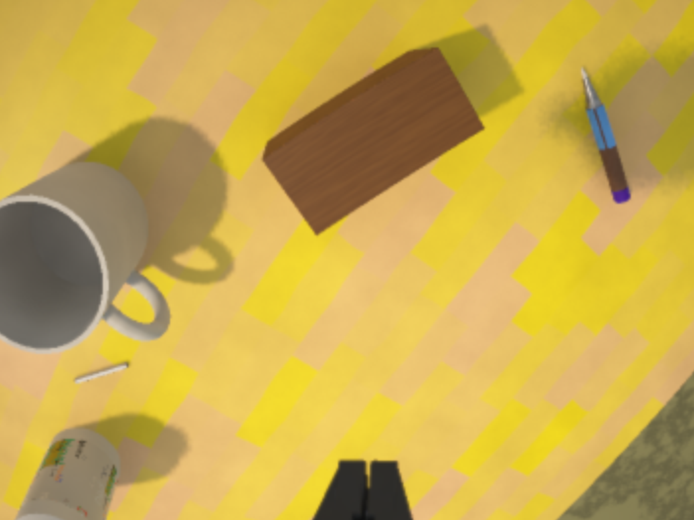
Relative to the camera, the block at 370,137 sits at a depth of 11.7in.
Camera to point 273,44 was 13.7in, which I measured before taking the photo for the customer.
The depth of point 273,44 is 13.7in.
